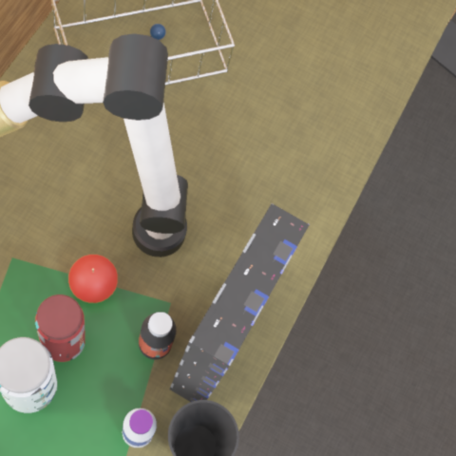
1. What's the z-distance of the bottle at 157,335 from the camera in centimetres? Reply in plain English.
The distance between the lens and the bottle at 157,335 is 113.4 cm.
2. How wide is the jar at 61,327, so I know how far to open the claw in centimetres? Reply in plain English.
The width of the jar at 61,327 is 5.8 cm.
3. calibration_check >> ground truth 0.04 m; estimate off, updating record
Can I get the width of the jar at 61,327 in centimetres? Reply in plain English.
Measured across, the jar at 61,327 comes to 4 cm.
